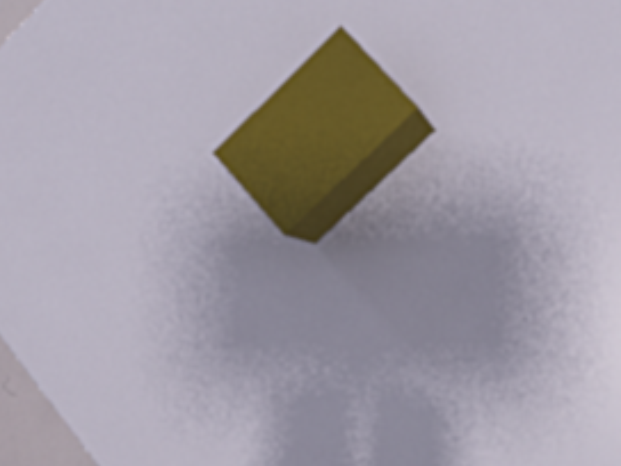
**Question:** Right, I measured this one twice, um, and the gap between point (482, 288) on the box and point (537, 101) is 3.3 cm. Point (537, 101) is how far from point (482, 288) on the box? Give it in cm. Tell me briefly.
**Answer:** No need to estimate: it's 3.3 cm.

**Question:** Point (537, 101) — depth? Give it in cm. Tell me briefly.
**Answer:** 15.8 cm from the camera.

